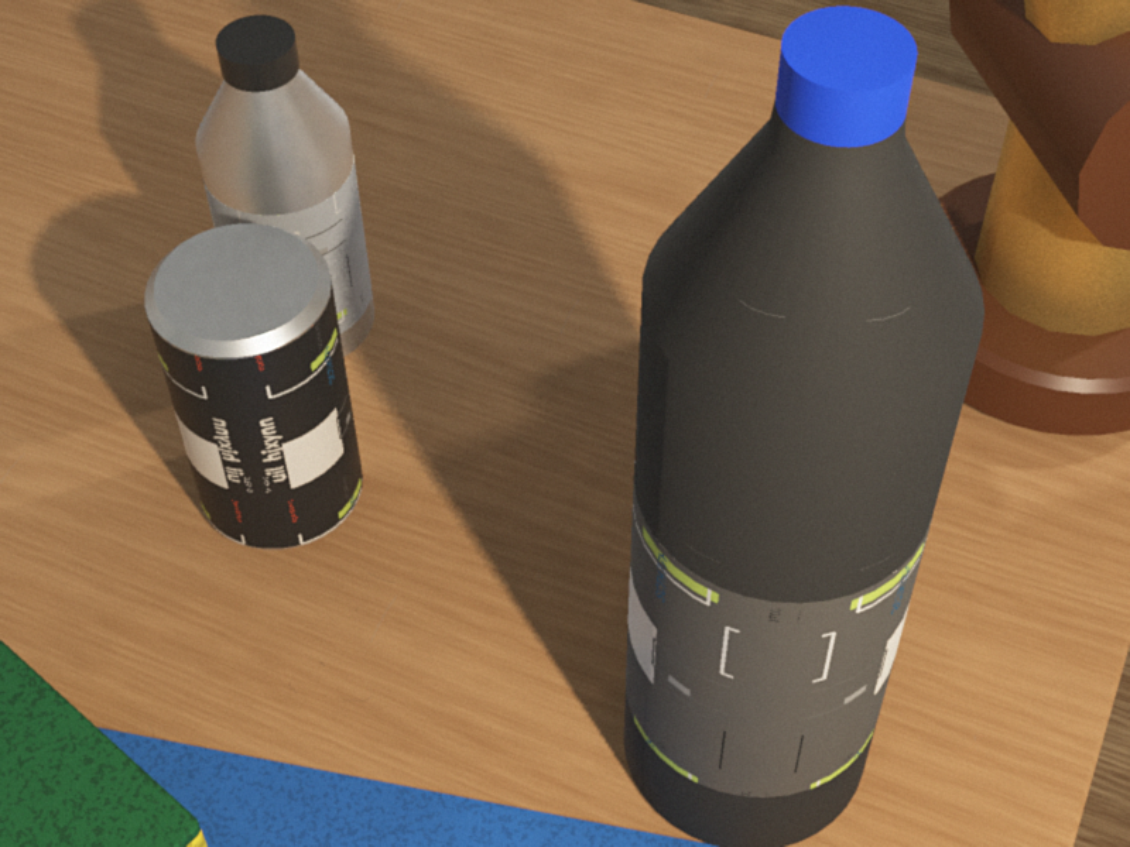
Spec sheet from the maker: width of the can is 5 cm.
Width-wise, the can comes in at 5 cm.
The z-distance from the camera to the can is 47 cm.
